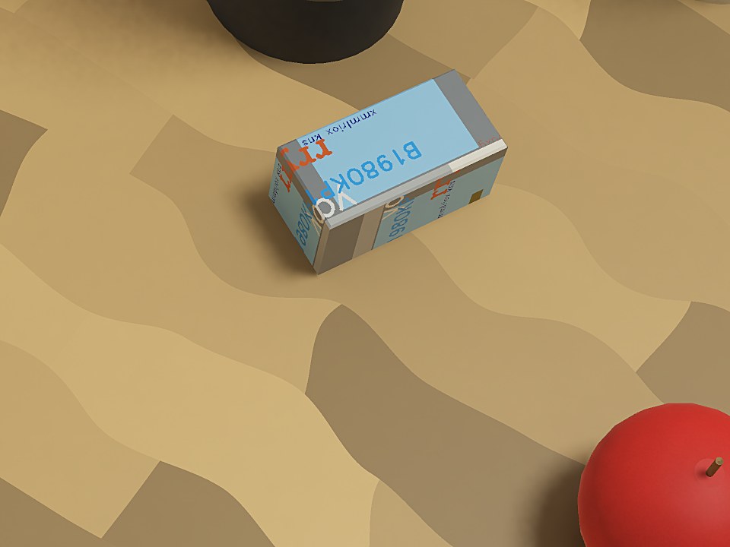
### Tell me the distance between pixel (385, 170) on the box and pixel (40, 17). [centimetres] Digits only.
14.5

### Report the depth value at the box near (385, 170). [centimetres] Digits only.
65.9

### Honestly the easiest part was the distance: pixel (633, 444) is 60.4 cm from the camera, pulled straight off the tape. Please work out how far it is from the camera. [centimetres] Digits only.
60.4

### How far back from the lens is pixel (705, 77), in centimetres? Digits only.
73.2

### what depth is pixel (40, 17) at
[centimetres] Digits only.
70.5

